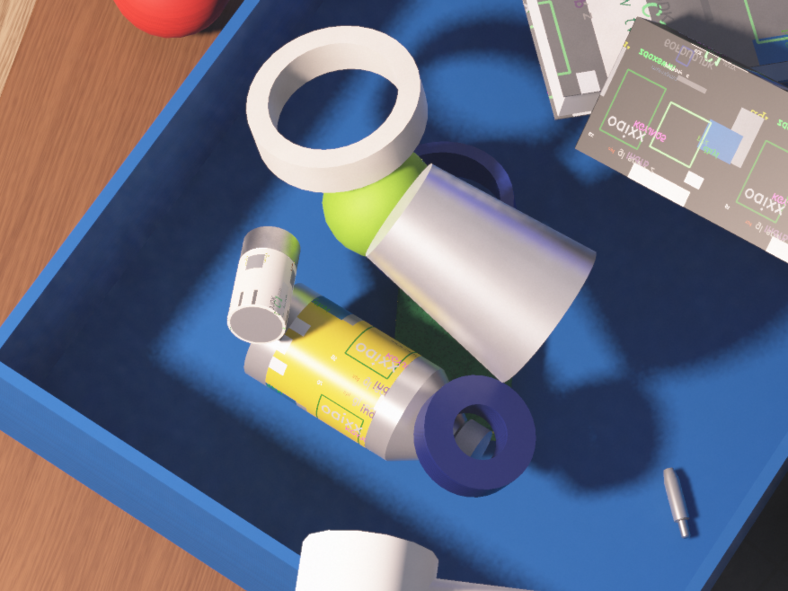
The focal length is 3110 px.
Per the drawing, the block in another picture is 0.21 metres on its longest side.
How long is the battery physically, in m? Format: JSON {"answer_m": 0.07}
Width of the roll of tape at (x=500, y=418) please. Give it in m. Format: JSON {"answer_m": 0.07}
